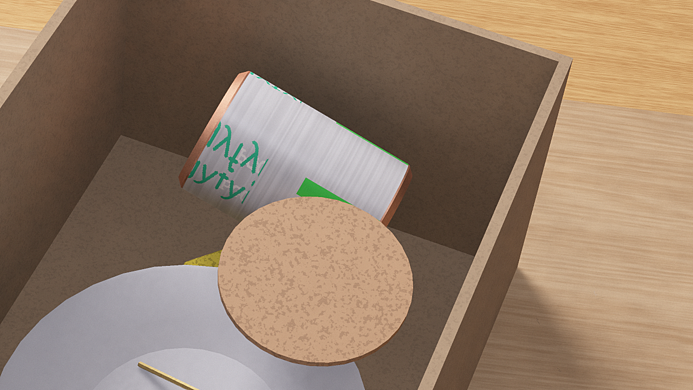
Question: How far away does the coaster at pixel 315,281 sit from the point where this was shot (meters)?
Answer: 1.064 meters

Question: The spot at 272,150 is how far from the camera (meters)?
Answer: 1.096 meters

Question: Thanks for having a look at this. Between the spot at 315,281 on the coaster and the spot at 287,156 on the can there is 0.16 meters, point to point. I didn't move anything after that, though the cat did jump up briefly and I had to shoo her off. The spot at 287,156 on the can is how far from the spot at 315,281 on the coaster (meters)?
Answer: 0.16 meters

